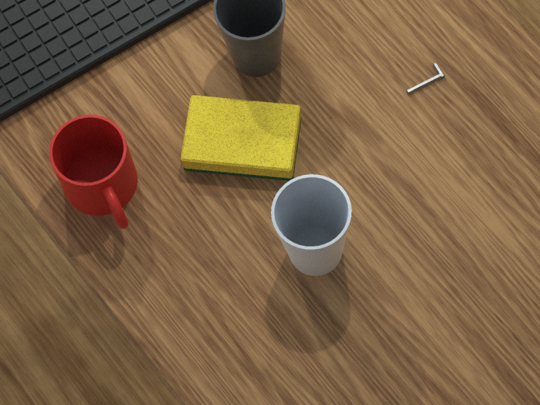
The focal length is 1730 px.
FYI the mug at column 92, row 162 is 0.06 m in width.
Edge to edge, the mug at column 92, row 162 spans 0.06 m.
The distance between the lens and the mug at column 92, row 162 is 1.47 m.
